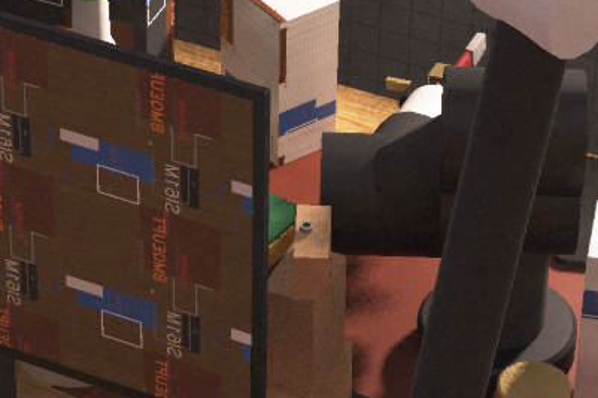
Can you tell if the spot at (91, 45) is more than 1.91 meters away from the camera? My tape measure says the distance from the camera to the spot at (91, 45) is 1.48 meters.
No
